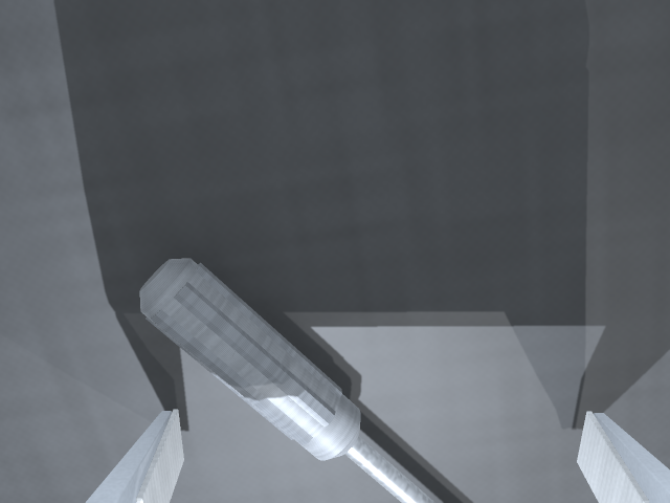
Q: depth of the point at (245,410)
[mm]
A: 145 mm
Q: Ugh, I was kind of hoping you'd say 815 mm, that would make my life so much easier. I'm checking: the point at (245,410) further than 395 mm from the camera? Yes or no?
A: no
